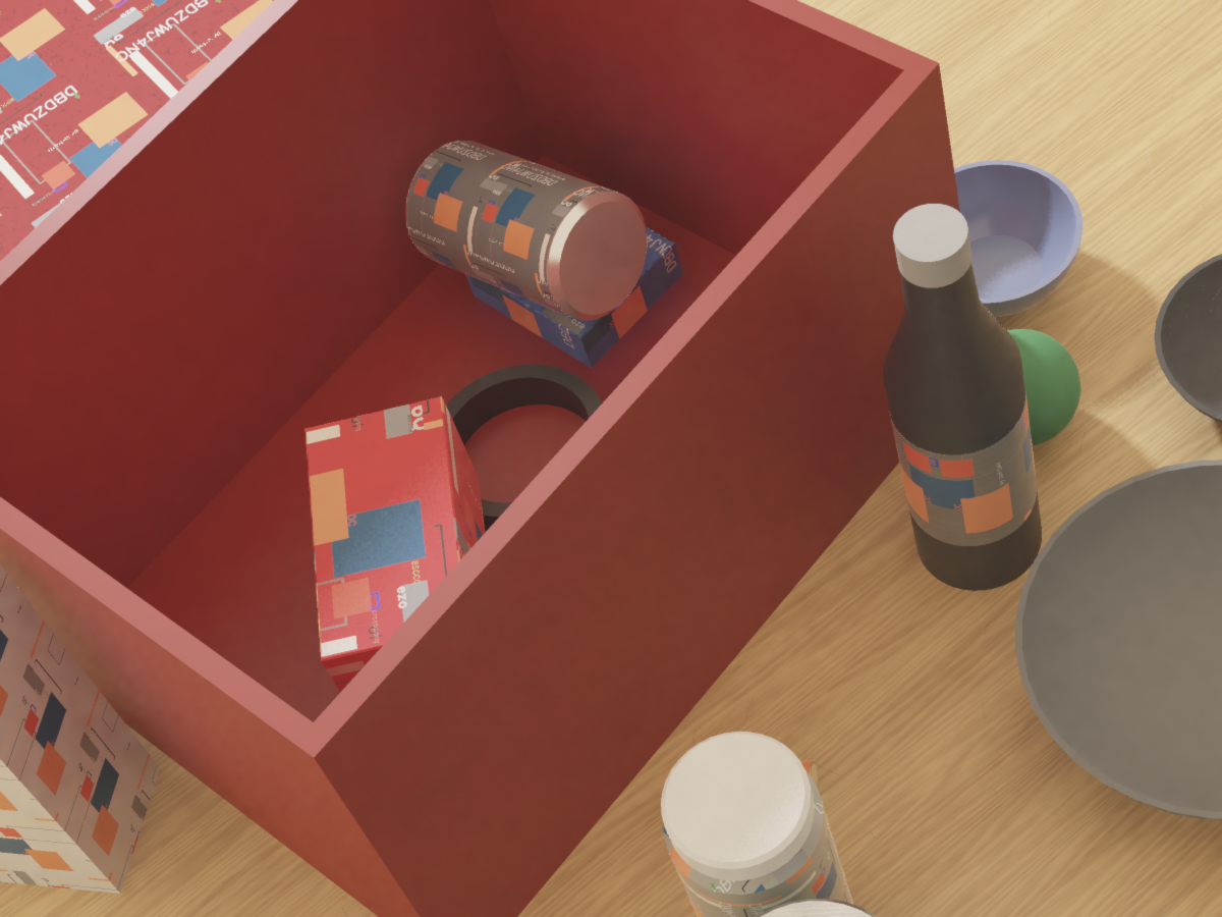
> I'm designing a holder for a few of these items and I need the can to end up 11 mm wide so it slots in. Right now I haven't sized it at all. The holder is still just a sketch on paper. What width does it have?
65 mm.
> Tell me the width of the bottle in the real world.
59 mm.
